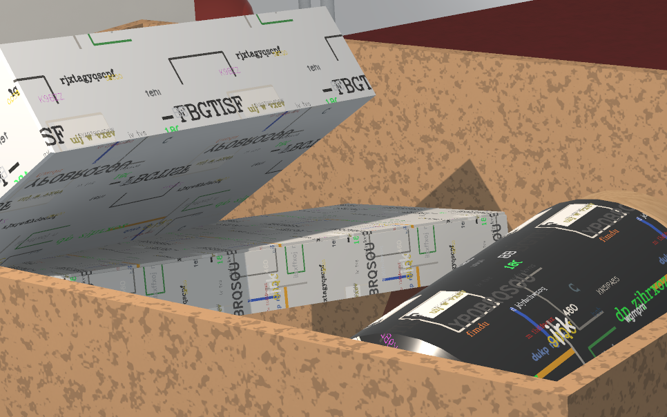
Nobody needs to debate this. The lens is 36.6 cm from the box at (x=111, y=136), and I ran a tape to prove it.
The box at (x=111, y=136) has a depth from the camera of 36.6 cm.
